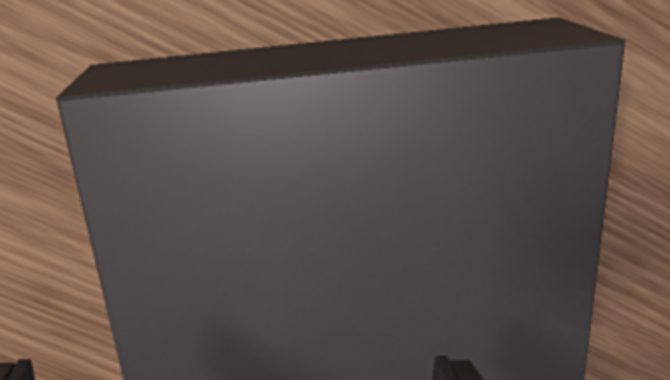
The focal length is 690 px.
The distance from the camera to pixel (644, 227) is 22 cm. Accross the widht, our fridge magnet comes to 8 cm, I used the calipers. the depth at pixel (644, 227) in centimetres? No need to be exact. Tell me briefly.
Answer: It's 22 cm away.
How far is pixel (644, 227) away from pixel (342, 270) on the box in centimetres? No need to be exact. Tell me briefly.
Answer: Straight line: 11 cm.
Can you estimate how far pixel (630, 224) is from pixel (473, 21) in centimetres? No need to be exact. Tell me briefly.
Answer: I get 8 cm.
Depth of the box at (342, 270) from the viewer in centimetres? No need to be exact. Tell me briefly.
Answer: That's 17 cm.
